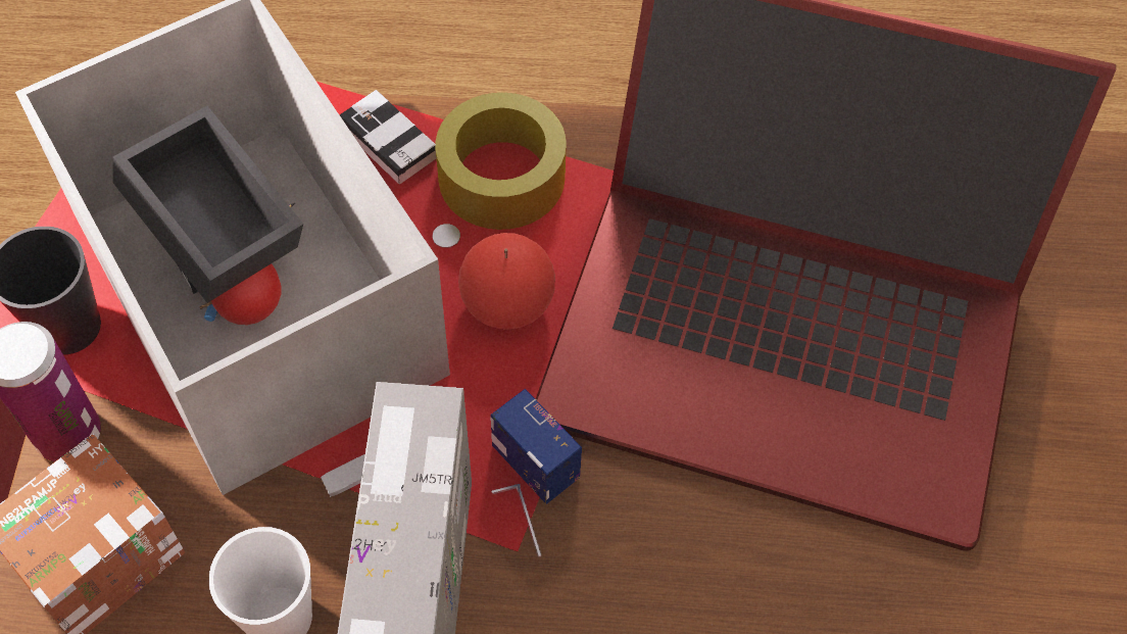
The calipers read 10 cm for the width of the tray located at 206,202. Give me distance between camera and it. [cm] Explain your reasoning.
Physical span: about 10.0 cm, as given
Endpoints: (154, 135), (260, 270)
Span in pixels = sqrt((260 - 154)^2 + (270 - 135)^2) = 172 px
Focal length: about 1420 px
Depth = focal length * physical span / span in pixels = 1420 * 10.0 / 172 = 82.6 cm
